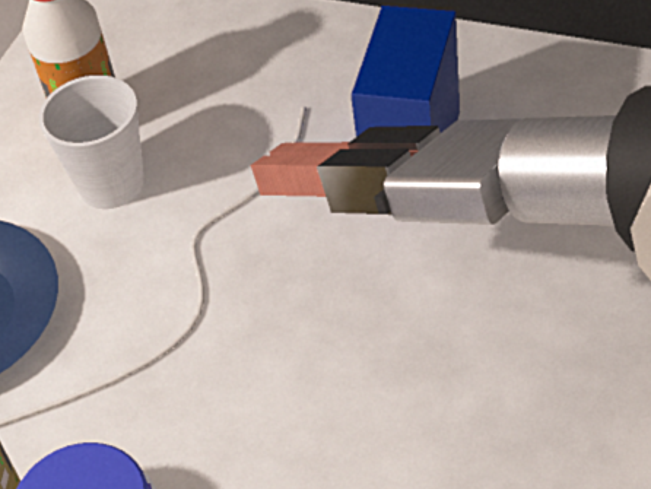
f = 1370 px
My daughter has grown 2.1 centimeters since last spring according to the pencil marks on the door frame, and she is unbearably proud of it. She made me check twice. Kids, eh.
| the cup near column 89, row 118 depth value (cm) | 99.5 |
